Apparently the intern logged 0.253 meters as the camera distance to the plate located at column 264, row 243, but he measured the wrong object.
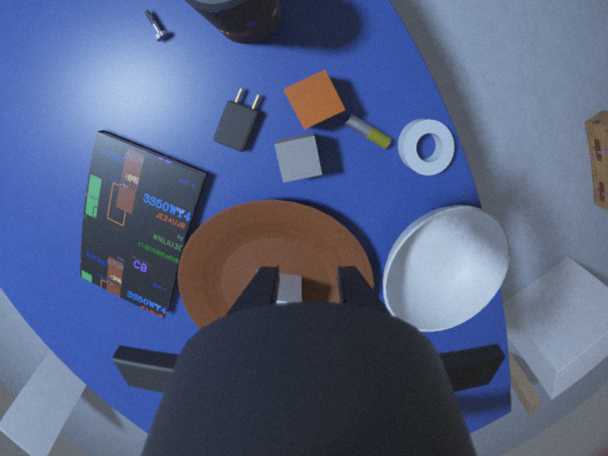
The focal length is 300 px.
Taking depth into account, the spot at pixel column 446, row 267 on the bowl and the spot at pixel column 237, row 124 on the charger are 0.309 meters apart.
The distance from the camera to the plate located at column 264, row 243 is 0.344 meters.
